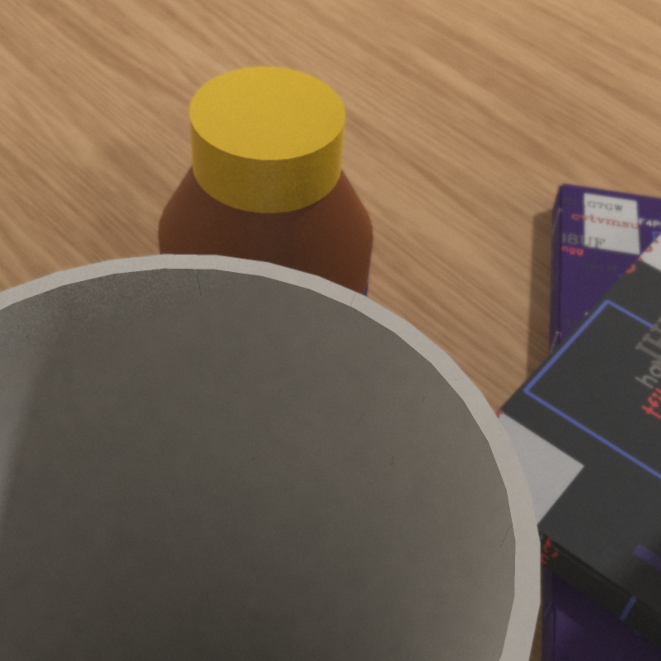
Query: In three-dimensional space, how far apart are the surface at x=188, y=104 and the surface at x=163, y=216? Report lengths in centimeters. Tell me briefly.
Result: About 15.8 cm, straight-line.
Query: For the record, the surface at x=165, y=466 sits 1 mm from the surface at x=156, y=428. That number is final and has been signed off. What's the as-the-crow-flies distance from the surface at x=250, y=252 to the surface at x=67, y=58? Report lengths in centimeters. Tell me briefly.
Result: Looks like 21.4 cm.
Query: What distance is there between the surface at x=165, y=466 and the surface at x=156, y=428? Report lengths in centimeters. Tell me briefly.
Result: That 1 mm doesn't fit this picture. I'd estimate 1 cm.
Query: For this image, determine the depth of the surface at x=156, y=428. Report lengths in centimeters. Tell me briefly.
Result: Somewhere near 17.1 cm.
